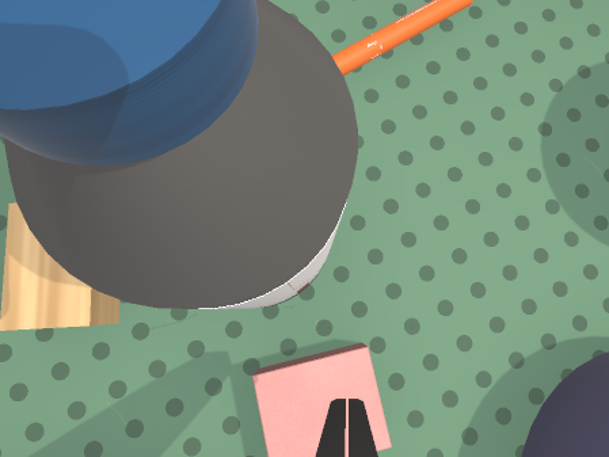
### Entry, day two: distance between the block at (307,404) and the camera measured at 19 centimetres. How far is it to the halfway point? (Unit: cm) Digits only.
9.5

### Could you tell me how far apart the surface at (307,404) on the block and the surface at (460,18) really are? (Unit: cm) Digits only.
20.9

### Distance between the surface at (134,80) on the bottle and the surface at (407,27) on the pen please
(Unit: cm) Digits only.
21.9

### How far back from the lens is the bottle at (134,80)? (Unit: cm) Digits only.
4.3

